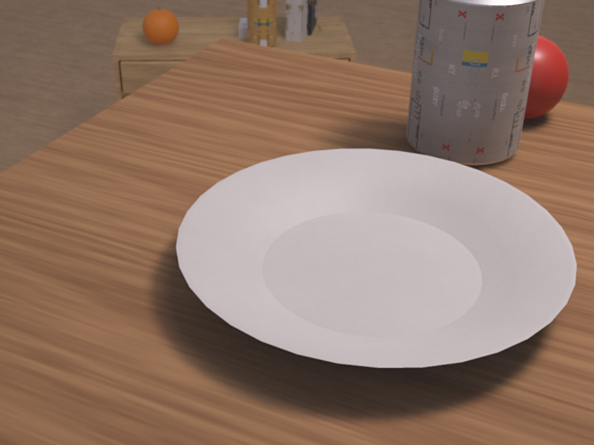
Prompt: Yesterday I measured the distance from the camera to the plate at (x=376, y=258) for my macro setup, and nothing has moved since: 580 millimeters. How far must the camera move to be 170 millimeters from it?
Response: 410 millimeters

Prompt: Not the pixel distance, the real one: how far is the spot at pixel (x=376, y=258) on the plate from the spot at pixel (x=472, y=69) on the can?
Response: 181 millimeters

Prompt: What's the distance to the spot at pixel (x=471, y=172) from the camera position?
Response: 637 millimeters

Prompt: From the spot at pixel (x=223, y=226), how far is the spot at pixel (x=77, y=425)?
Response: 183 millimeters

